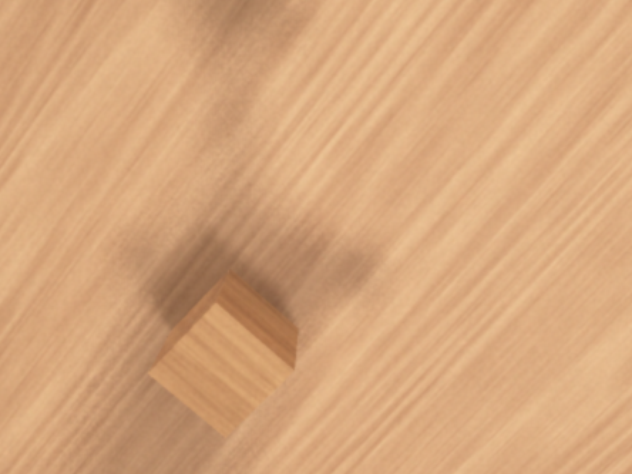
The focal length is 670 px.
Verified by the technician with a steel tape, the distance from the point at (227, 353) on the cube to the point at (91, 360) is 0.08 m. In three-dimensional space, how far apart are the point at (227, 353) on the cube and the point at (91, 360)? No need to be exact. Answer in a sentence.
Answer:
The Euclidean distance from the point at (227, 353) on the cube to the point at (91, 360) measures 0.08 m.
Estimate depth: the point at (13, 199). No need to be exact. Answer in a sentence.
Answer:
The point at (13, 199) has a depth from the camera of 0.28 m.
